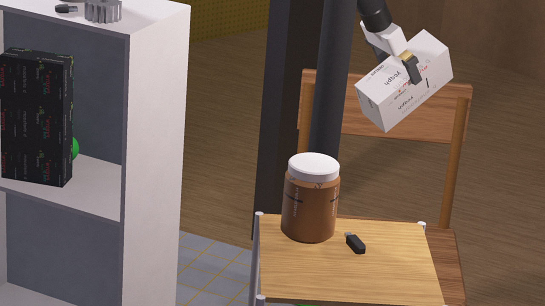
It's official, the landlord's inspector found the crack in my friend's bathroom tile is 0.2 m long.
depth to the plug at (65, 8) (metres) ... 1.5
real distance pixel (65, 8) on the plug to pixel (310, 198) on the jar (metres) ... 0.4
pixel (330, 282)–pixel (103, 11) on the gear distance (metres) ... 0.5
